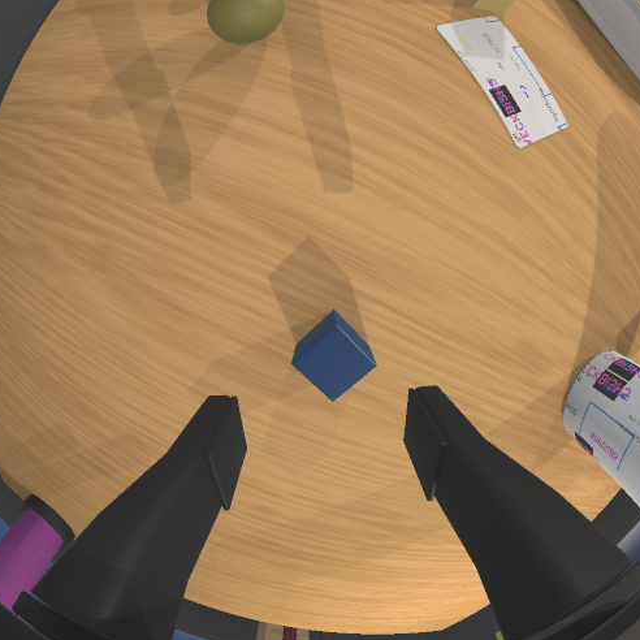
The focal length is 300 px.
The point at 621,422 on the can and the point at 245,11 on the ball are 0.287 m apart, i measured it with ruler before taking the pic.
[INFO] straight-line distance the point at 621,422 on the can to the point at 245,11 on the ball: 0.287 m
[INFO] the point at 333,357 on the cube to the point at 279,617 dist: 0.42 m
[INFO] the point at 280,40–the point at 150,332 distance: 0.176 m
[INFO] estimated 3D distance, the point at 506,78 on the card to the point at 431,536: 0.338 m
